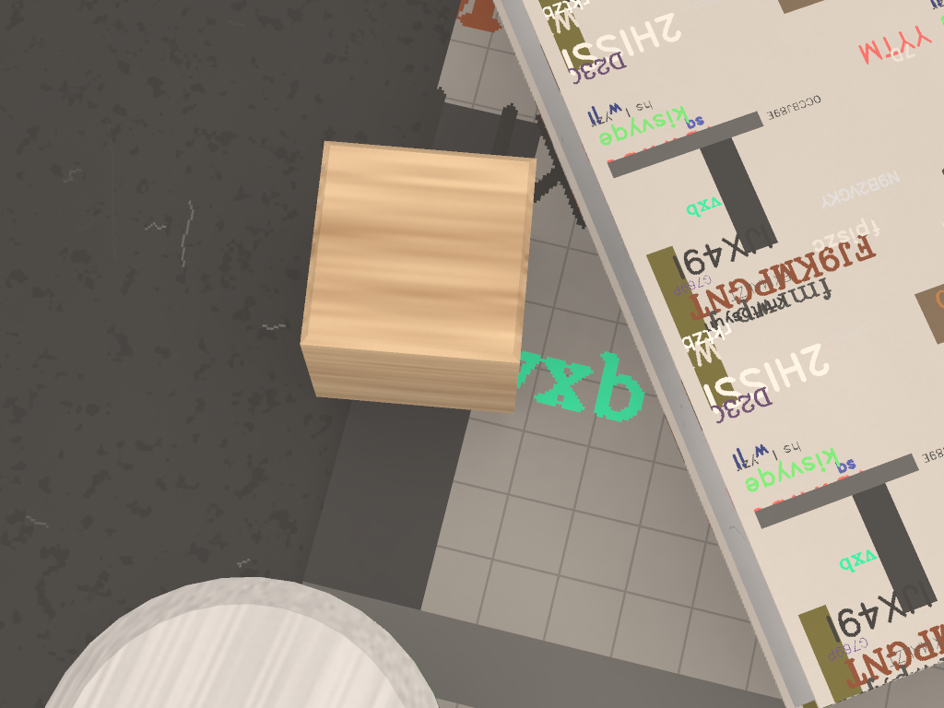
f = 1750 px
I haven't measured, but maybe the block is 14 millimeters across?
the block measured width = 41 millimeters
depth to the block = 326 millimeters
